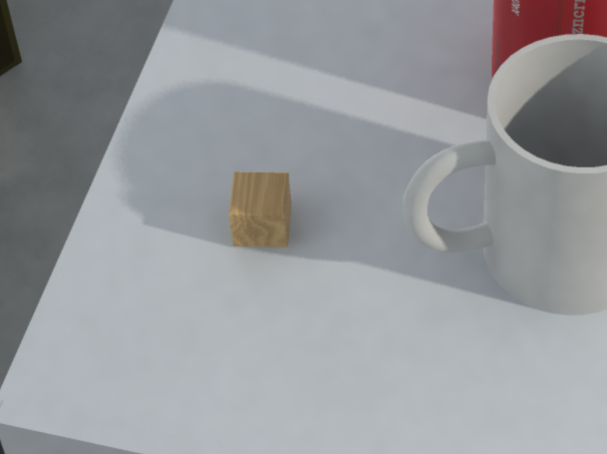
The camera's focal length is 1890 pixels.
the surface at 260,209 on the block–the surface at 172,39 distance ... 136 millimetres
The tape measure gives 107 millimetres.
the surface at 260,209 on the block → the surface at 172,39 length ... 107 millimetres
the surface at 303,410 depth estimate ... 608 millimetres
